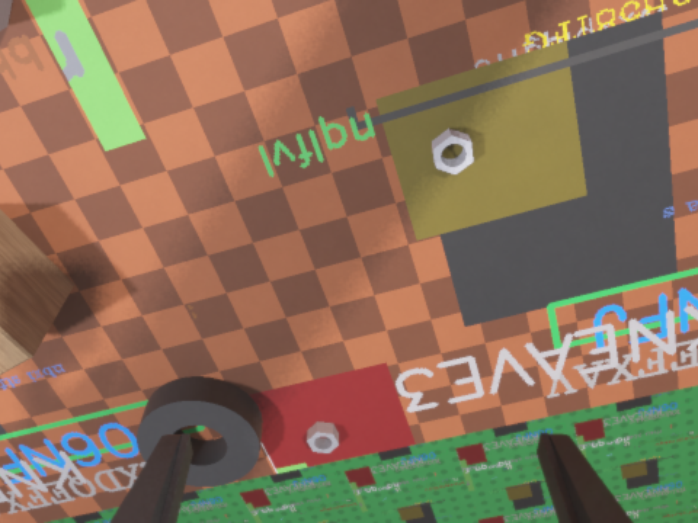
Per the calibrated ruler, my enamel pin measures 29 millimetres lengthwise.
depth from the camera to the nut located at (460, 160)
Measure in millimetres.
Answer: Roughly 299 millimetres from the viewpoint.
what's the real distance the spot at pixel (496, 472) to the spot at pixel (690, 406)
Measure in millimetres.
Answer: Around 478 millimetres.
